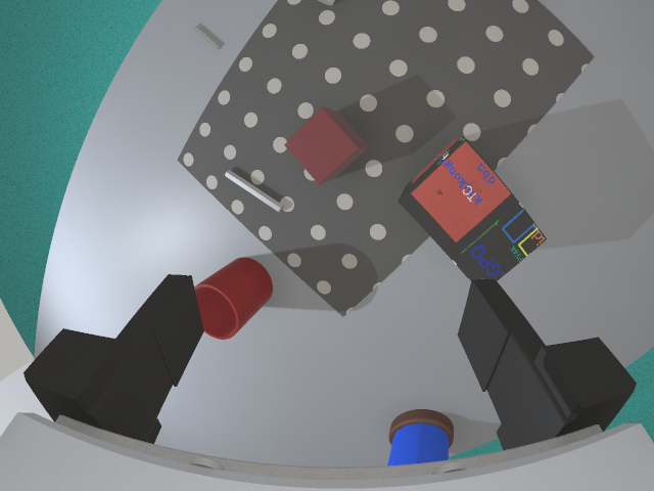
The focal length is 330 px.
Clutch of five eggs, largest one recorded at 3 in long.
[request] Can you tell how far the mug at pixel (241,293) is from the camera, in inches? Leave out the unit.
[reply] 13
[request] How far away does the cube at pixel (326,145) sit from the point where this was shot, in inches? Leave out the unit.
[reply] 10
